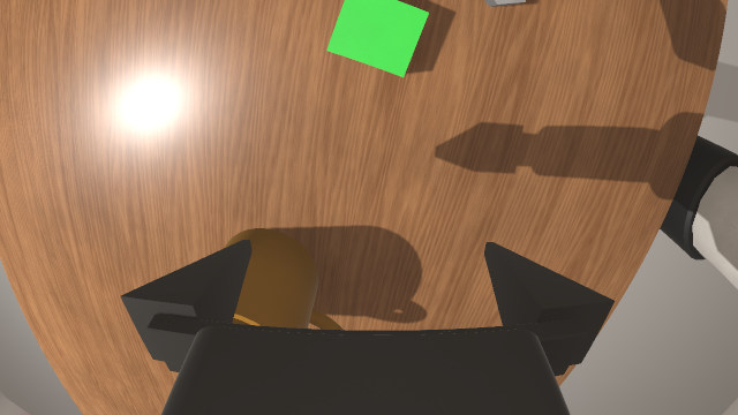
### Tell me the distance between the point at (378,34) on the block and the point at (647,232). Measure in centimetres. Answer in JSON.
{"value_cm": 23.2}

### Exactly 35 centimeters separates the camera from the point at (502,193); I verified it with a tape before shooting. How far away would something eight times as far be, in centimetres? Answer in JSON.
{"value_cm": 280}

